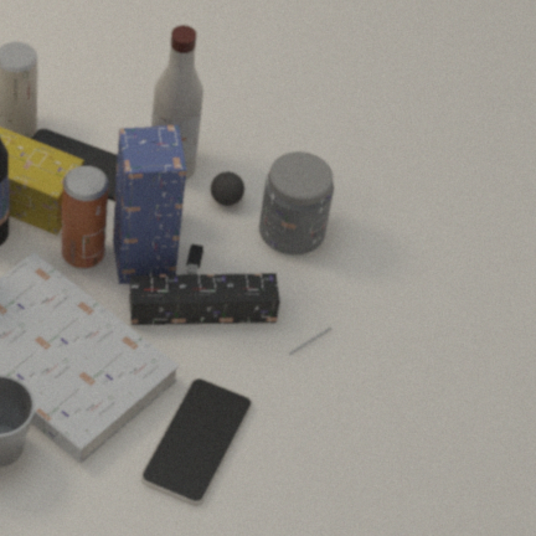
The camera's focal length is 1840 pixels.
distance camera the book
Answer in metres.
2.1 m
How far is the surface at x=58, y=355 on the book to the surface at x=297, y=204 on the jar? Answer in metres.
0.34 m
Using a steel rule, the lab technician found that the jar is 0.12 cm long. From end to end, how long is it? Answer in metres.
About 0.12 m, going by the photo. Is 0.12 cm a typo?
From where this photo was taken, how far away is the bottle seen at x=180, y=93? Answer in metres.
2.19 m
